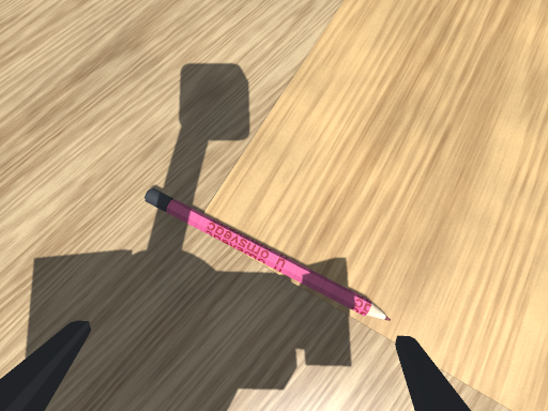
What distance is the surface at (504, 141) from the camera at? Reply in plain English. The surface at (504, 141) sits about 181 millimetres away.
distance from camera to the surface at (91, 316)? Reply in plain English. Looks like 152 millimetres.
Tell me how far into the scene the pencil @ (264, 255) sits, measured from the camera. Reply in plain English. 153 millimetres.
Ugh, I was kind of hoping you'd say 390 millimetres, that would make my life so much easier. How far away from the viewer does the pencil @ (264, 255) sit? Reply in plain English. Around 153 millimetres.
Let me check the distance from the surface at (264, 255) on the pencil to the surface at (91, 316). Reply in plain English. Roughly 83 millimetres.
